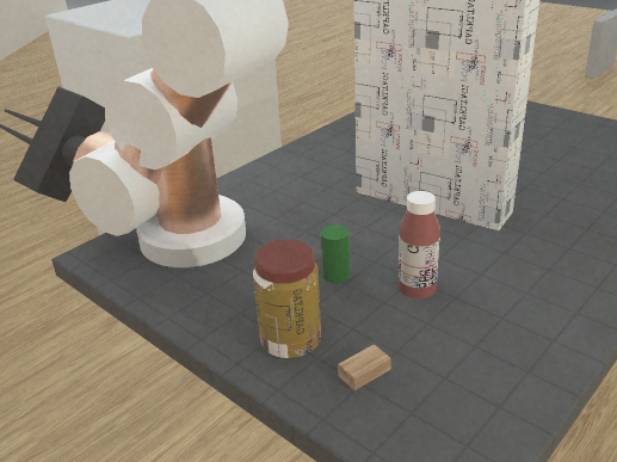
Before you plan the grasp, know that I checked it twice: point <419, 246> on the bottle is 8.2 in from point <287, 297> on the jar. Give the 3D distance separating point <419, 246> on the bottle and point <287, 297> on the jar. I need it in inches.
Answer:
8.2 in.
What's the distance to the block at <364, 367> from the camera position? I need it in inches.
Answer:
Approximately 30.5 in.
